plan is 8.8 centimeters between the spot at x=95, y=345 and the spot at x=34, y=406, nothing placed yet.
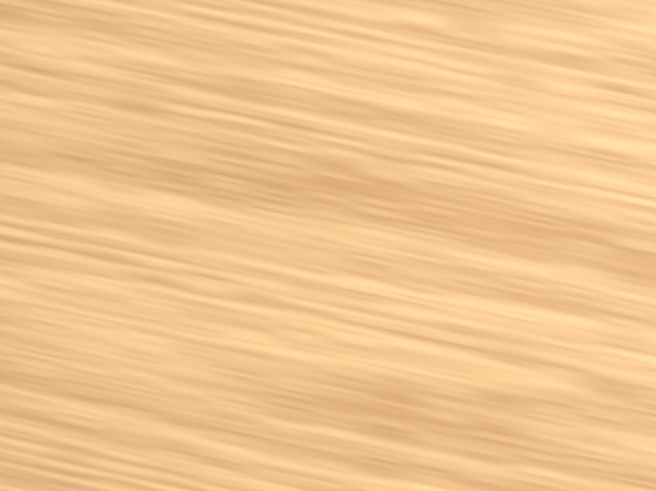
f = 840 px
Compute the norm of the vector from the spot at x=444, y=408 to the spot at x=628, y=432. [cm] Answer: 4
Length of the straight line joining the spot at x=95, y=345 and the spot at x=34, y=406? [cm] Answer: 2
